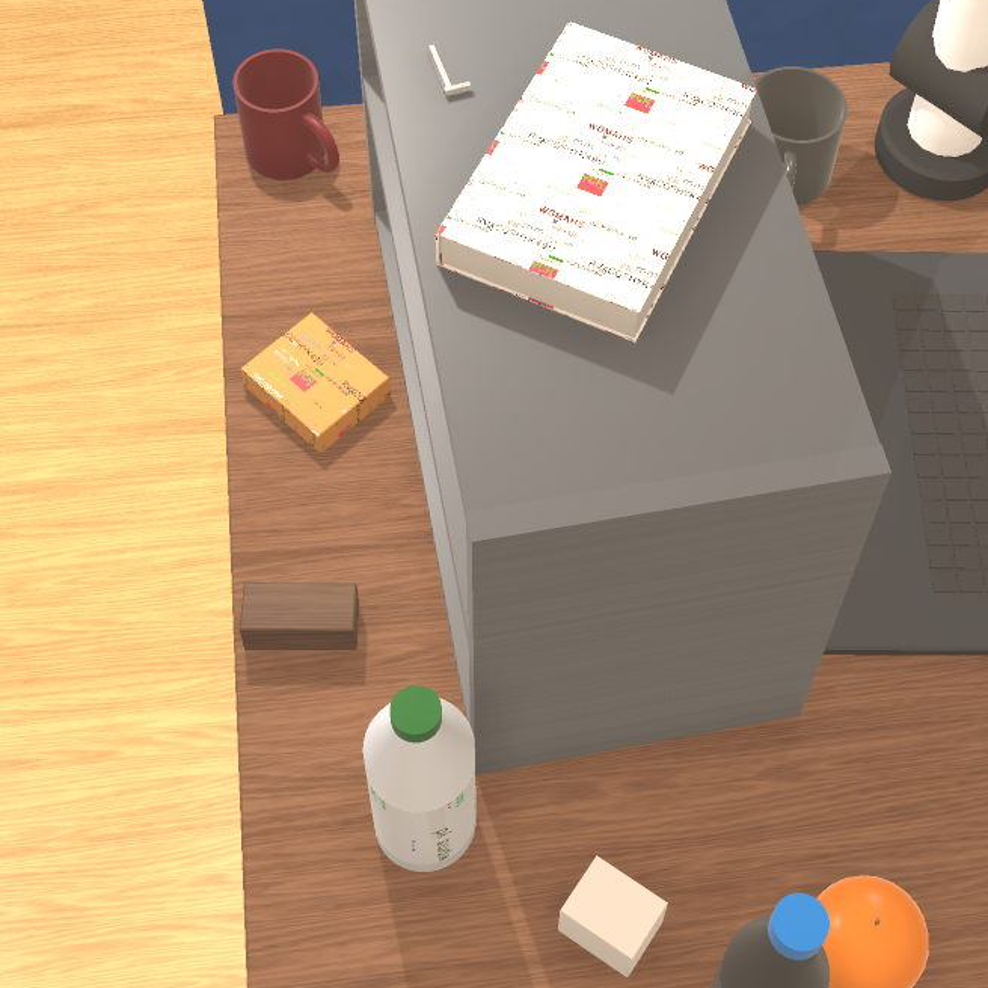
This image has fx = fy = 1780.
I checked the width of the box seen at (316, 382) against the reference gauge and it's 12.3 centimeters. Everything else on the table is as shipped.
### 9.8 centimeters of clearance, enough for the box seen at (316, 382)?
No.

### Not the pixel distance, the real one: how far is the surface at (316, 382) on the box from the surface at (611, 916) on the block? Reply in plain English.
The straight-line distance between the surface at (316, 382) on the box and the surface at (611, 916) on the block is 61.8 centimeters.

